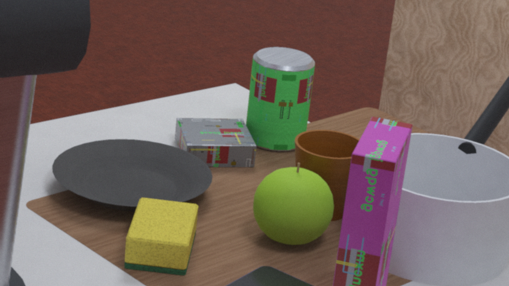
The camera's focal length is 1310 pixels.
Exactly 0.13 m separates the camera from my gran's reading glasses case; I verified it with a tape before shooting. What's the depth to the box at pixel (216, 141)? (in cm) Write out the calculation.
True size ~ 9.5 cm
Edge pixels: (176, 142), (254, 143)
Size in the image = sqrt((254 - 176)**2 + (143 - 142)**2) = 78 px
Depth = focal length * true size / size in the image = 1310 * 9.5 / 78 = 159.6 cm
